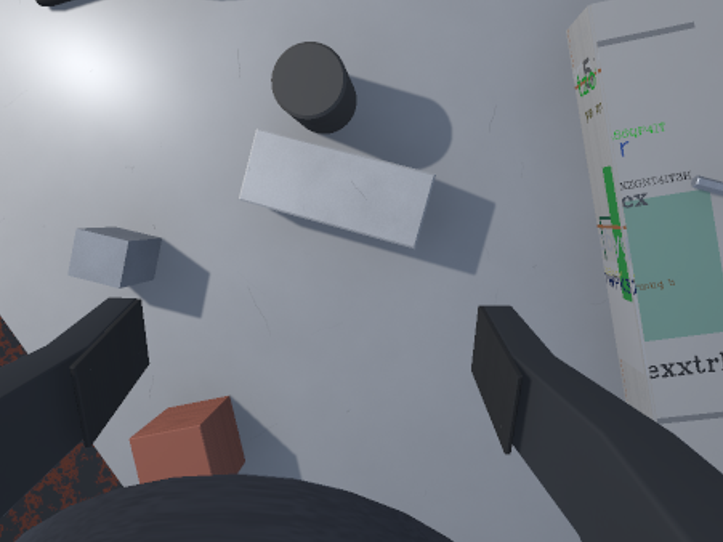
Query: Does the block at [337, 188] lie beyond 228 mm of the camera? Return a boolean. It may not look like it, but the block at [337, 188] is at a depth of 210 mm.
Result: false
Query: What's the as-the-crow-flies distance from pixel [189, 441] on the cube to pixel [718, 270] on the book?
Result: I get 237 mm.
